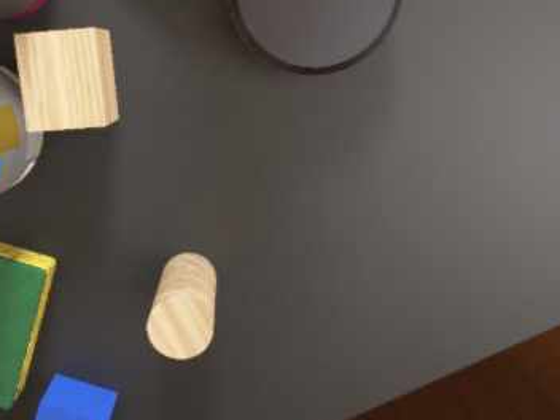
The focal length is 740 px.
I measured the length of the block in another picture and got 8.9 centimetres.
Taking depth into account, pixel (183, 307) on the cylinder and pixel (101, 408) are 11 centimetres apart.
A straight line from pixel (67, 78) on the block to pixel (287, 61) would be 10.8 centimetres long.
